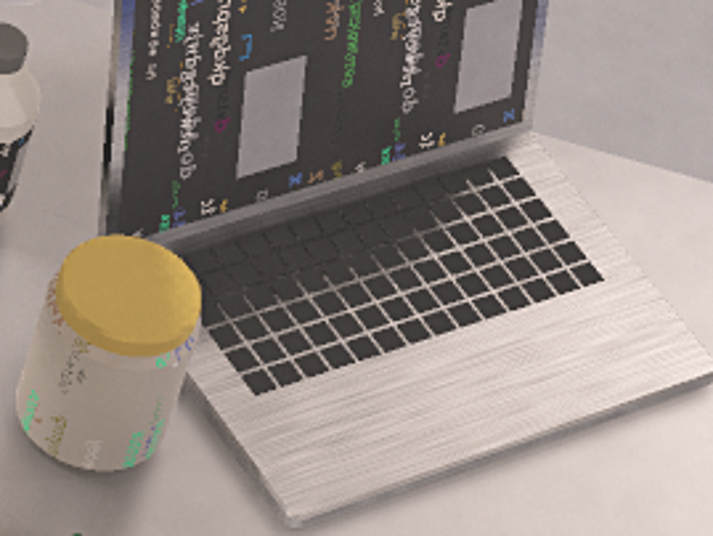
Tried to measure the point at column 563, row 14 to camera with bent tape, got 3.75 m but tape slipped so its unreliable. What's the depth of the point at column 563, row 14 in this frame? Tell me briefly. Looks like 4.15 m.
